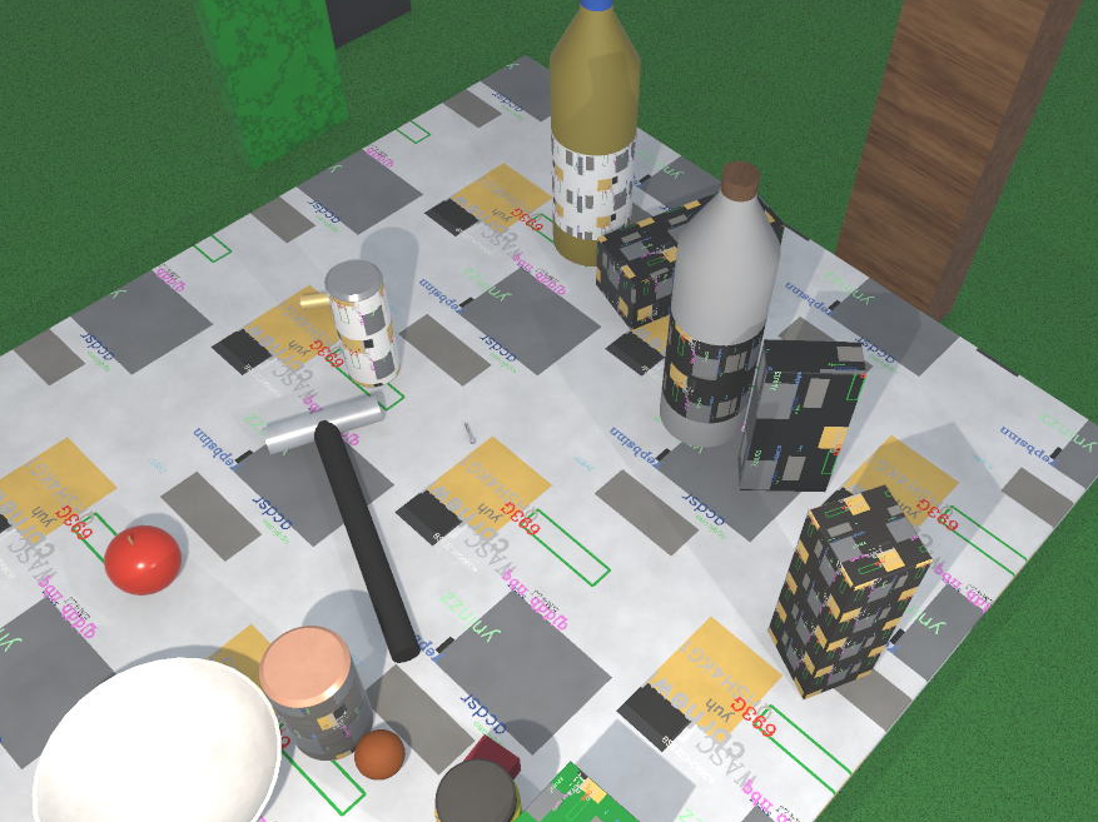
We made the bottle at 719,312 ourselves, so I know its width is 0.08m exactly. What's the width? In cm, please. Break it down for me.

Actual span ≈ 8.0 cm (your figure)
Answer: 8.0 cm
